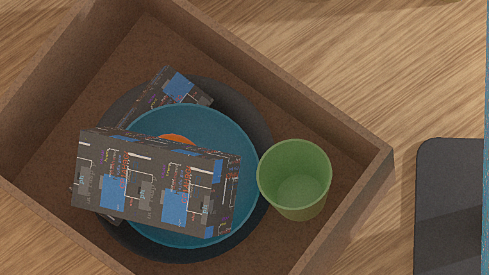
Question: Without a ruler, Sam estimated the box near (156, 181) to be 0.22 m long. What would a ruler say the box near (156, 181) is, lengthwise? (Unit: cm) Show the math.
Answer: Depth ≈ 212.4 cm
Endpoints: (75, 164), (234, 200)
Apparent size = √((234 − 75)² + (200 − 164)²) = 163 px
Focal length ≈ 1860 px
Physical size = depth × apparent size / focal length = 212.4 × 163 / 1860 = 18.6 cm
